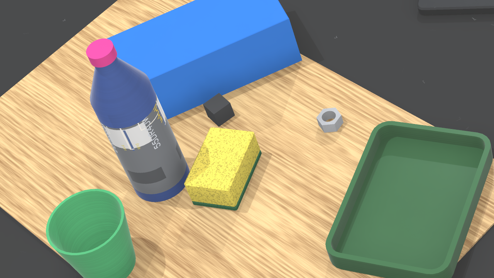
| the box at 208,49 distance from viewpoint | 4.9 feet |
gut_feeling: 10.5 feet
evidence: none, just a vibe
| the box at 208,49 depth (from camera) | 4.9 feet |
